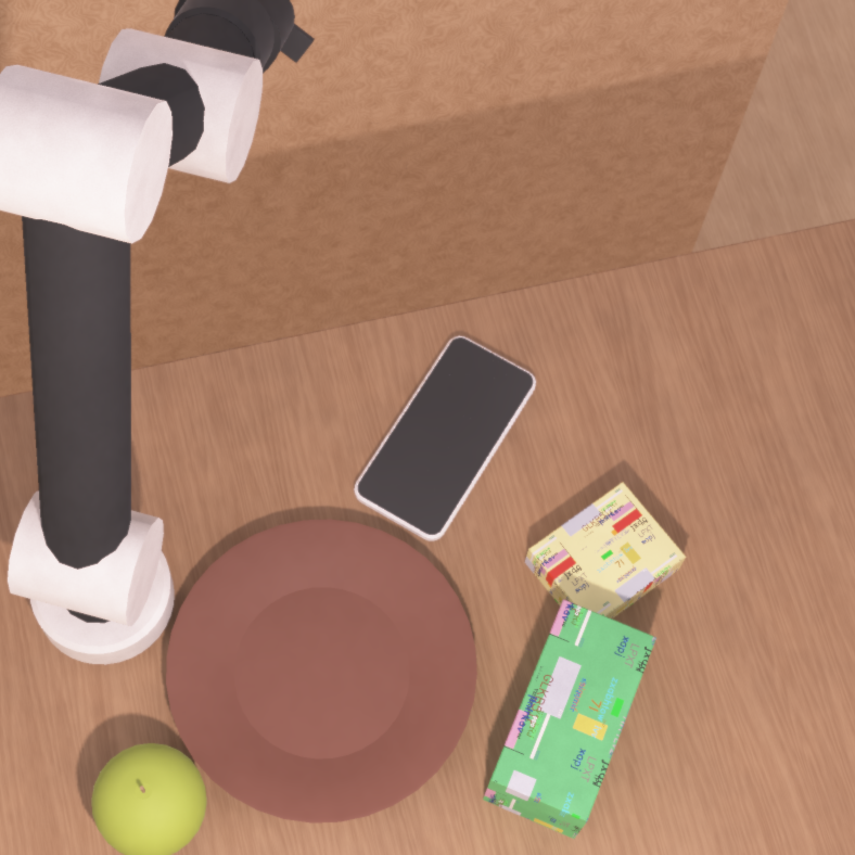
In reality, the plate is 20.9 centimeters wide.
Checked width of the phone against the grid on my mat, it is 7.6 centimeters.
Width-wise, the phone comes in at 7.6 centimeters.
